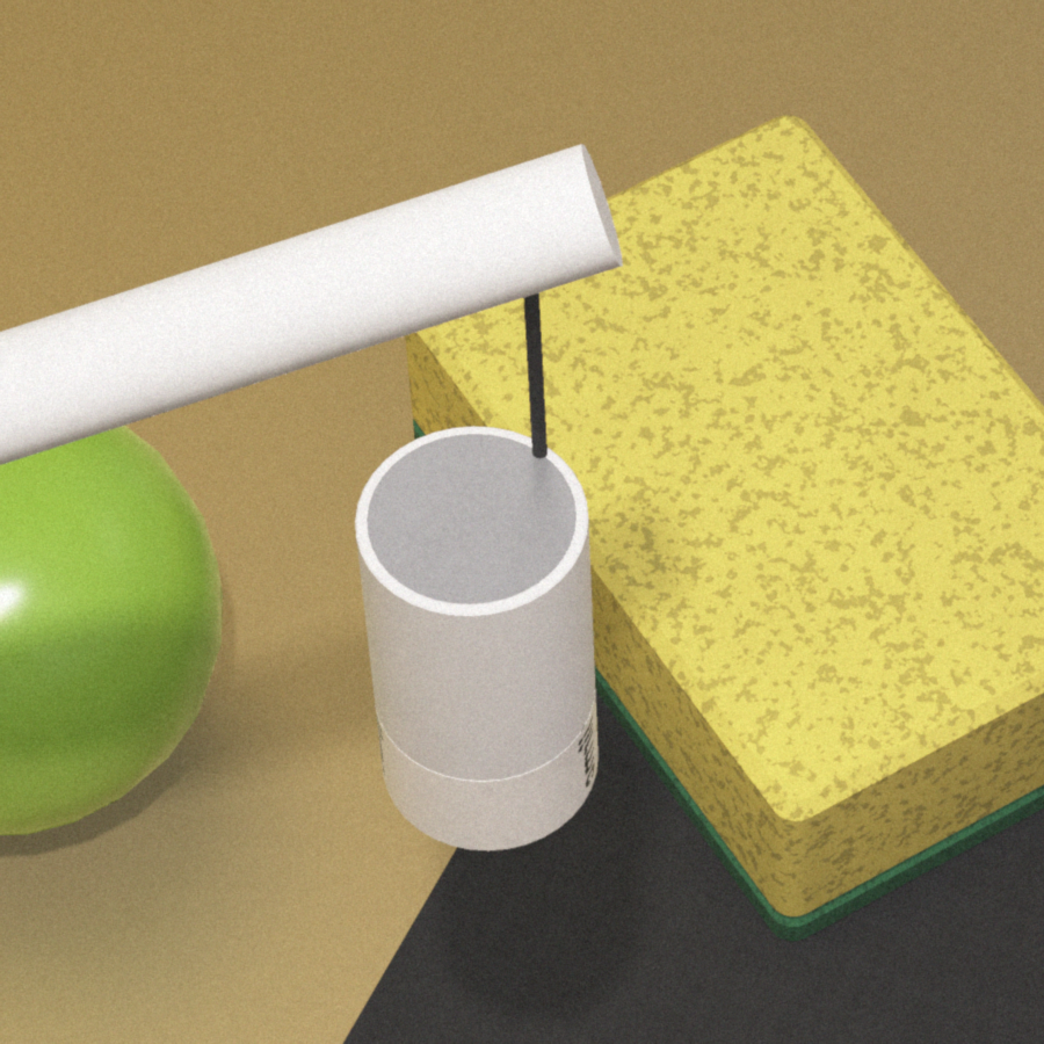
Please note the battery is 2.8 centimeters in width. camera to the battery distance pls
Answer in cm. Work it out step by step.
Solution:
Actual size = 2.8 cm, as given
Opposite edges: (369, 647), (591, 630)
Apparent size = √((591 - 369)² + (647 - 630)²) = 223 px
Focal length ≈ 4520 px
Depth = focal length · actual size / apparent size = 4520 · 2.8 / 223 = 56.8 cm
